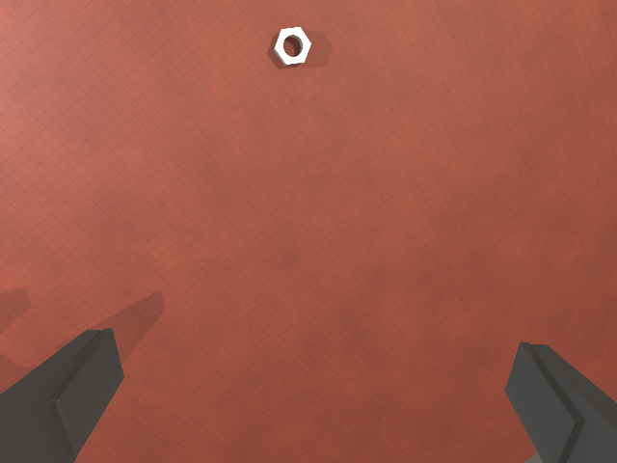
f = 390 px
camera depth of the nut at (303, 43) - 31 cm
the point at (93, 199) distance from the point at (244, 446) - 33 cm
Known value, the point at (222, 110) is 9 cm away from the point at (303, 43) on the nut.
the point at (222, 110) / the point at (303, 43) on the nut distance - 9 cm
